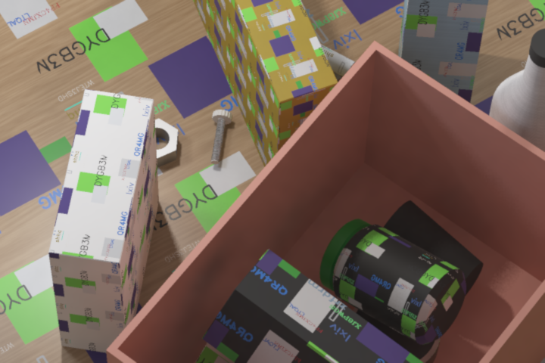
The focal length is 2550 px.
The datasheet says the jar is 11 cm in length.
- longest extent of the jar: 11 cm.
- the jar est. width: 6 cm.
